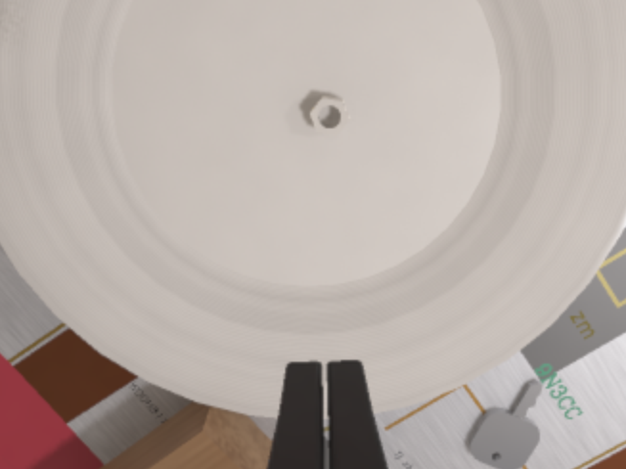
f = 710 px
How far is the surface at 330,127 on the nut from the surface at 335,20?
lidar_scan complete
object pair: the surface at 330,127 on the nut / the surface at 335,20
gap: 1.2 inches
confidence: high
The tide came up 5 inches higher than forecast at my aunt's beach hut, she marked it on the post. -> 1.2 inches
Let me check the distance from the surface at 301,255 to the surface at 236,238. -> 0.8 inches
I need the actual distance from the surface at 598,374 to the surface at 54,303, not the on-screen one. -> 7 inches
